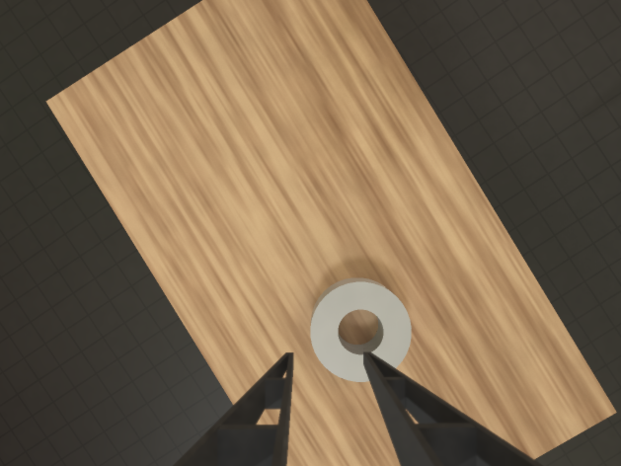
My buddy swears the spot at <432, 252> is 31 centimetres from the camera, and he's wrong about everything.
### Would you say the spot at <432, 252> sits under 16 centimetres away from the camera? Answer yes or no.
no

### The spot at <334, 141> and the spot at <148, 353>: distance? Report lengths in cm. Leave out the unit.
22

